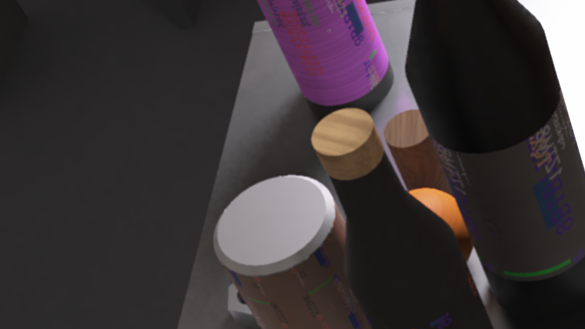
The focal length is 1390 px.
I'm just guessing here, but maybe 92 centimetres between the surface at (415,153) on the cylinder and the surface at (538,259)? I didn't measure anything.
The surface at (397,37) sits 104.5 centimetres from the camera.
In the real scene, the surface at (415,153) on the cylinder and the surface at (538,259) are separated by 13 centimetres, point to point.
